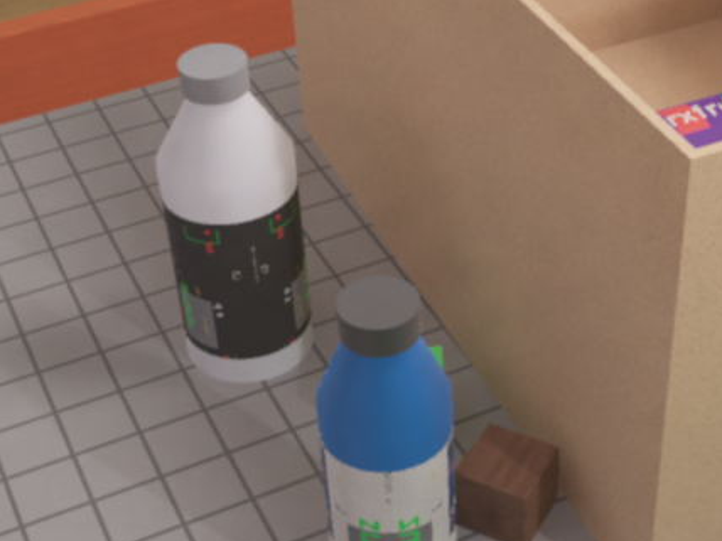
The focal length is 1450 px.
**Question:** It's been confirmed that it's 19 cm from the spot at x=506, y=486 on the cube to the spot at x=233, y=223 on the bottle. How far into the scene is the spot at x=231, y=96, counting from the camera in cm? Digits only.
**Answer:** 71

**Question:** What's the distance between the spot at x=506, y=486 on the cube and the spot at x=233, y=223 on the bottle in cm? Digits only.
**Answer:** 19

